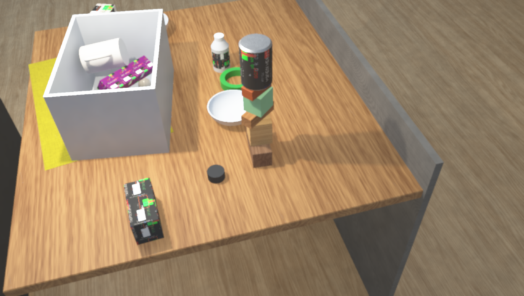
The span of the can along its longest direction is 12.5 cm.
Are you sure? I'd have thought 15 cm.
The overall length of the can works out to 12.5 cm.
